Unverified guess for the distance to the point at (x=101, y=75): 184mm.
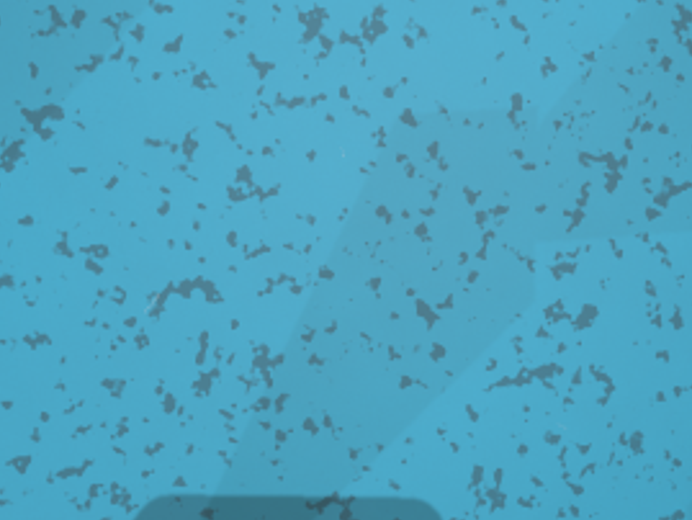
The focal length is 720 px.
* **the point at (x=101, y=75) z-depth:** 167mm
